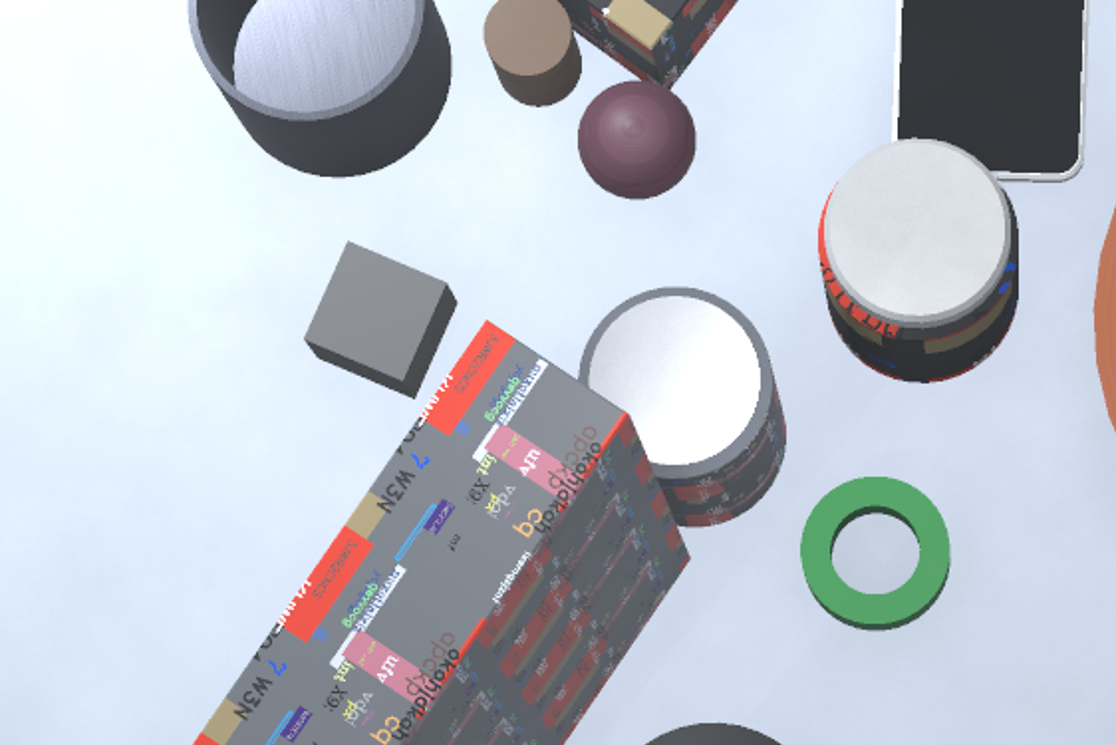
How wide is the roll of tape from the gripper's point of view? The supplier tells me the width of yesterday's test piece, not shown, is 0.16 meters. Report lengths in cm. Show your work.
Depth ≈ 189.8 cm
Opposite edges: (801, 554), (950, 554)
Span in pixels = 950 − 801 = 149 px
Focal length ≈ 5330 px
Actual span = depth × span in pixels ÷ focal length = 189.8 × 149 ÷ 5330 = 5.3 cm
